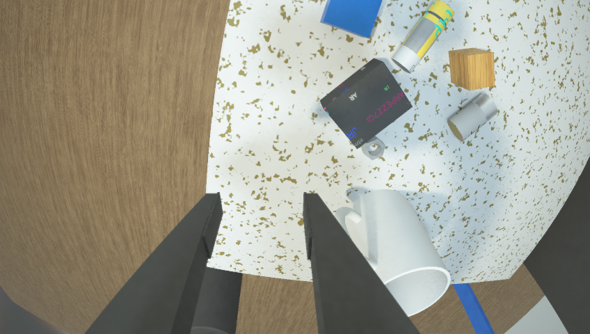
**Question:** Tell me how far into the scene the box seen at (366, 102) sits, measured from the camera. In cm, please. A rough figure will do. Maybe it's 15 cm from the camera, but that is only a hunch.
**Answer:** Roughly 20 cm

